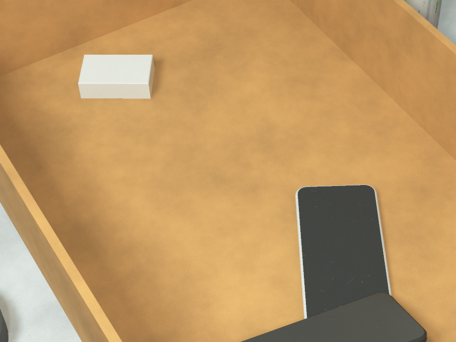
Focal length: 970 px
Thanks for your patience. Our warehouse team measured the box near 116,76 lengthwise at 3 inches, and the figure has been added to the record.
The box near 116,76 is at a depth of 40 inches.
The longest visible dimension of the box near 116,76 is 3 inches.
